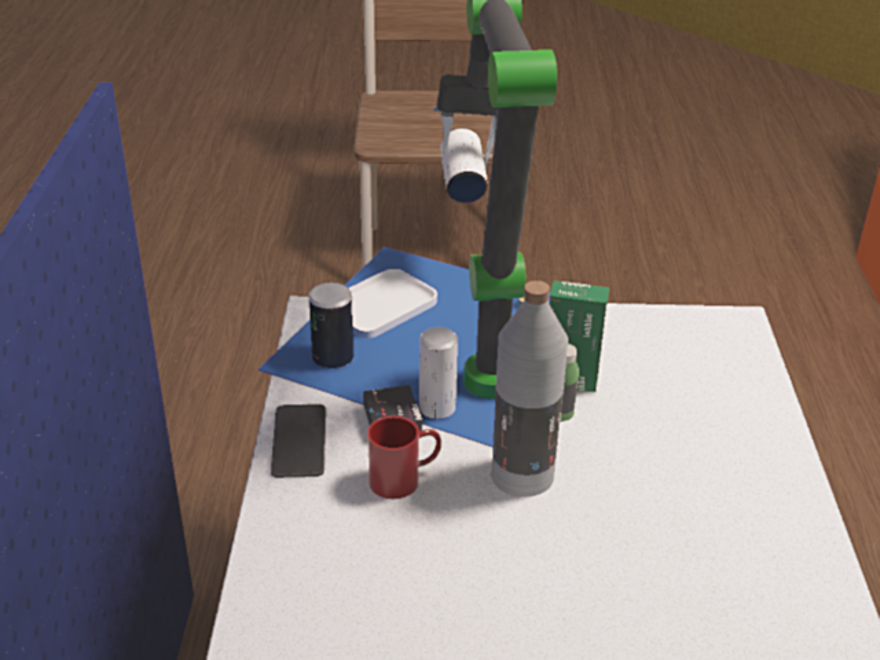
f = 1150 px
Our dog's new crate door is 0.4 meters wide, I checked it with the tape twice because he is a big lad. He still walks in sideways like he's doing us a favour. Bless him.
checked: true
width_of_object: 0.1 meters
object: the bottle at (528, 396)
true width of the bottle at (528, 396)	0.1 meters
